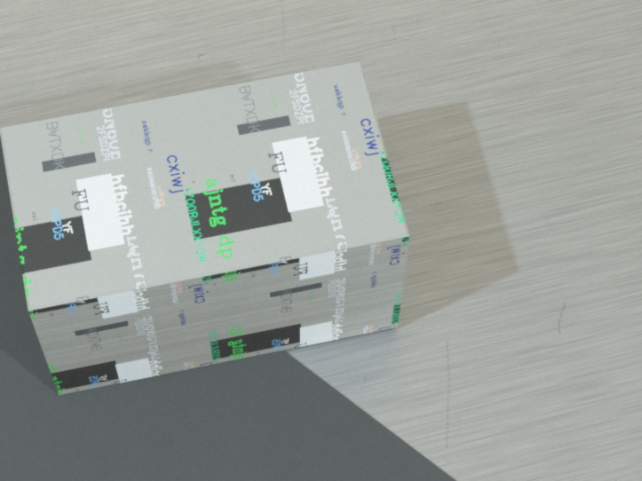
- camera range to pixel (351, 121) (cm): 54.3
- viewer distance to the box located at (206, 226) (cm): 52.5
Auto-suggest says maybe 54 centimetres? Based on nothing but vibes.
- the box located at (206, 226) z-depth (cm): 52.5
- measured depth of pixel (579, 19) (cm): 65.3
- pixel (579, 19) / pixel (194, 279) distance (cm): 22
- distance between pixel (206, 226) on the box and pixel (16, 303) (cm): 10.4
